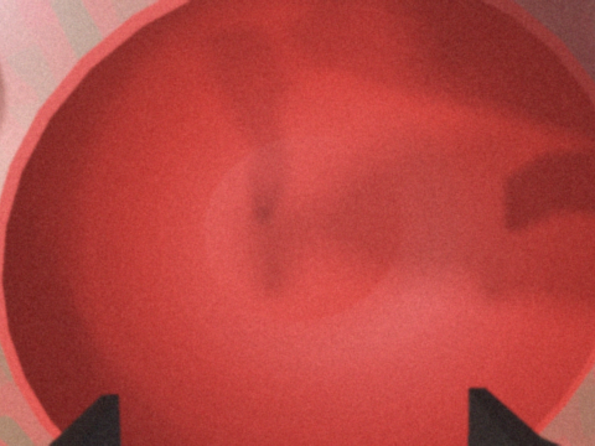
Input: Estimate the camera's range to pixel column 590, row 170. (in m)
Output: approximately 0.169 m
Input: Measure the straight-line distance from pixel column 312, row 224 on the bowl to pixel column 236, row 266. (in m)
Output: approximately 0.032 m
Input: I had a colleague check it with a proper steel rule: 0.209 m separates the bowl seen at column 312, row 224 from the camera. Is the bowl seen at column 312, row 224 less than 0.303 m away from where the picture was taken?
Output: yes
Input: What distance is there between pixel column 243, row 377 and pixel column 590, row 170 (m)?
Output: approximately 0.14 m
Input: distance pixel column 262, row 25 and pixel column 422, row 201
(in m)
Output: approximately 0.089 m
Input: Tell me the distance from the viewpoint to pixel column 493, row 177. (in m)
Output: approximately 0.196 m
